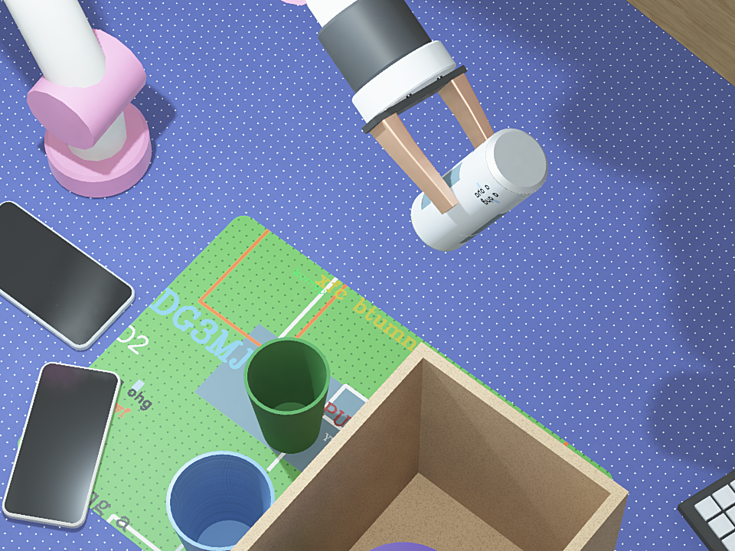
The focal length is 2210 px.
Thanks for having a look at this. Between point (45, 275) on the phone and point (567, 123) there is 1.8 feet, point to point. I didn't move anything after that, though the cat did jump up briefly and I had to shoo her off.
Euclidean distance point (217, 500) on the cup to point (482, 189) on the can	1.4 feet.
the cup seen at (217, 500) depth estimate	6.6 feet.
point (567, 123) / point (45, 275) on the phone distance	1.8 feet.
